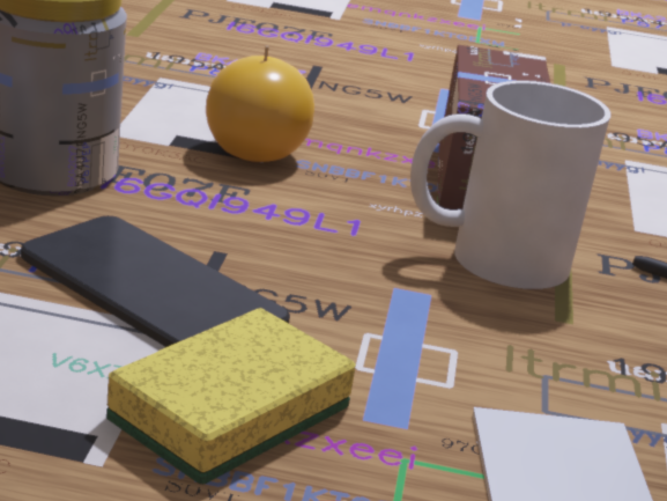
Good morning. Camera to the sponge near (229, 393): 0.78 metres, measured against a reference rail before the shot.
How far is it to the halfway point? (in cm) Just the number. 39
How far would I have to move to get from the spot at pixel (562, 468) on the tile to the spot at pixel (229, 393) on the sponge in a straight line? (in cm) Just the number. 21.8
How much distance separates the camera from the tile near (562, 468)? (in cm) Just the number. 81.1
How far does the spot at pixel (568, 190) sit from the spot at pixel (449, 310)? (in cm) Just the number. 13.3
